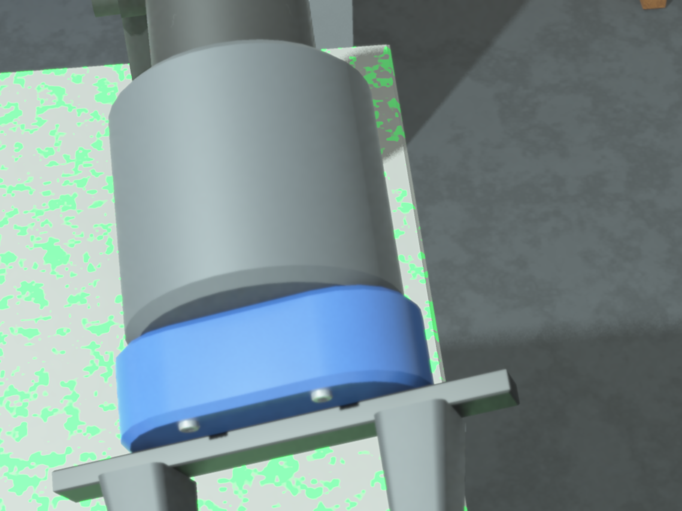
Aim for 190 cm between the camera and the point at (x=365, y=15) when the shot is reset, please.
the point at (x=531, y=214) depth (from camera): 185 cm
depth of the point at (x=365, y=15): 211.4 cm
